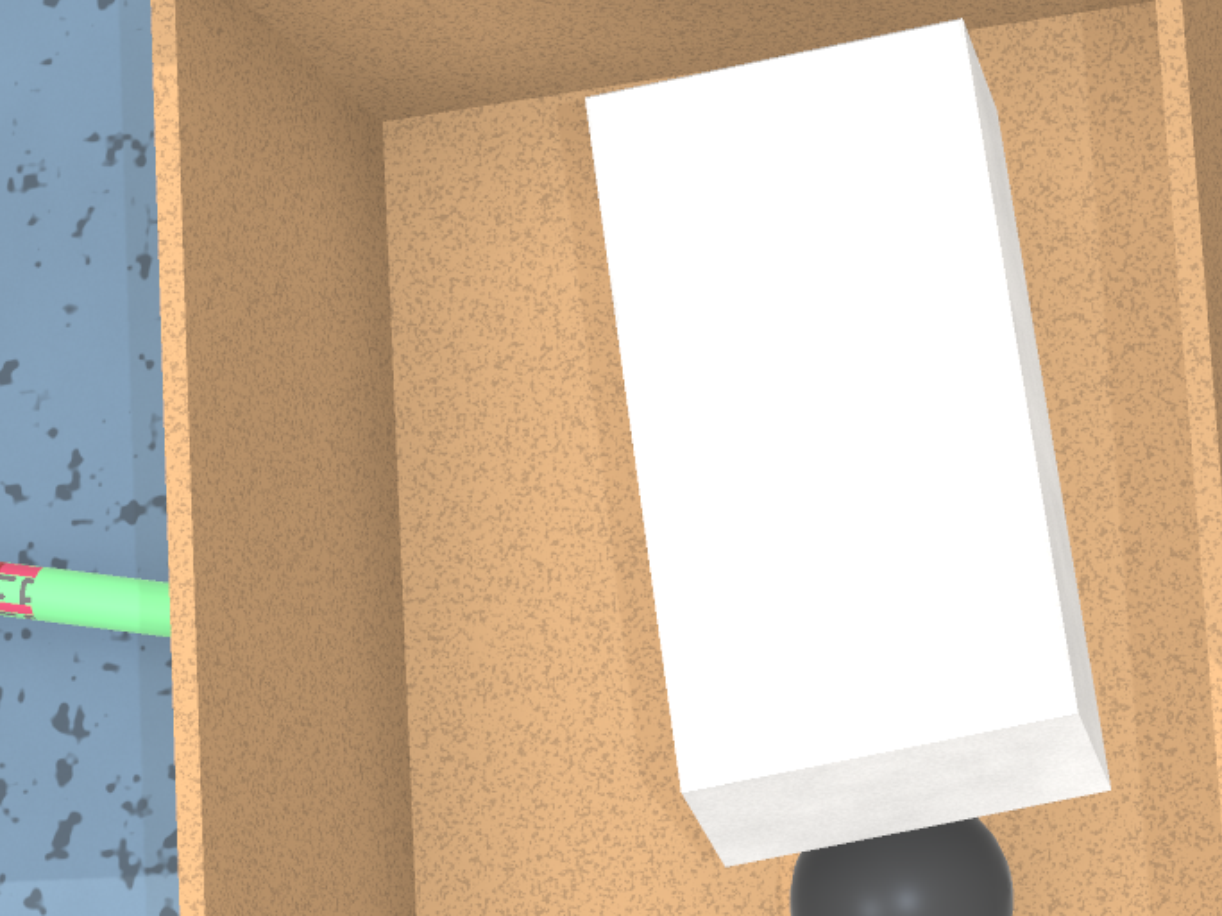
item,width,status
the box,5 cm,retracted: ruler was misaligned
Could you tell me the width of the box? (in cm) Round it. 8 cm.
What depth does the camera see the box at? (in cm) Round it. 129 cm.
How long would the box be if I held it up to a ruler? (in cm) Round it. 15 cm.
